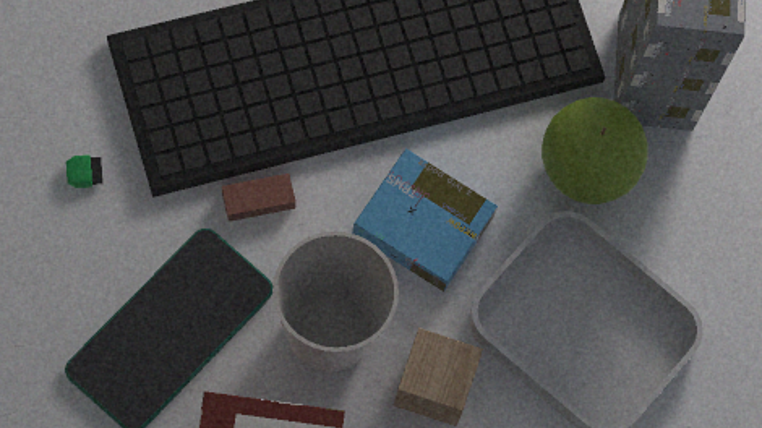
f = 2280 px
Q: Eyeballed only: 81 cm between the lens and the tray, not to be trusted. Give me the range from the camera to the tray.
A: 171 cm
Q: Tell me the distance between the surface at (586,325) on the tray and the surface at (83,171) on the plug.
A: 39 cm
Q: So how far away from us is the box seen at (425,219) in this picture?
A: 169 cm
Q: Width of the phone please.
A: 7 cm
